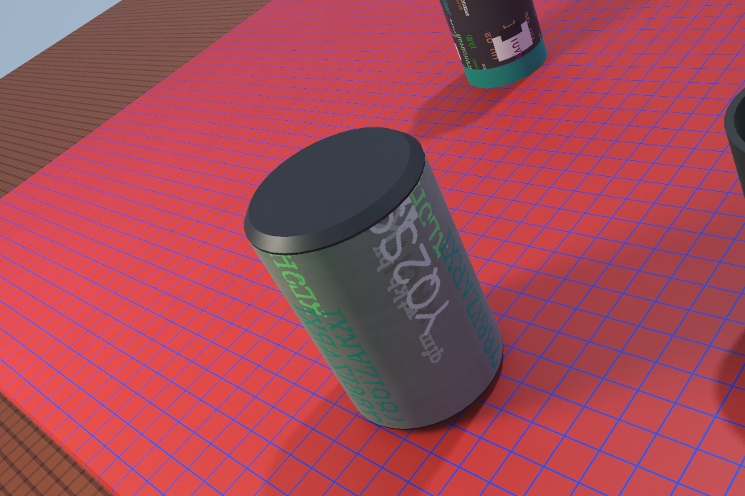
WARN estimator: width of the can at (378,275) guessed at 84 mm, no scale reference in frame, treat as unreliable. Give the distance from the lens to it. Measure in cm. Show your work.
Physical span ≈ 6.9 cm
Opposite edges: (297, 316), (463, 246)
Span in the image = √((463 − 297)² + (316 − 246)²) = 180 px
Focal length ≈ 750 px
Distance from the camera = focal length × physical span ÷ span in the image = 750 × 6.9 ÷ 180 = 28.8 cm
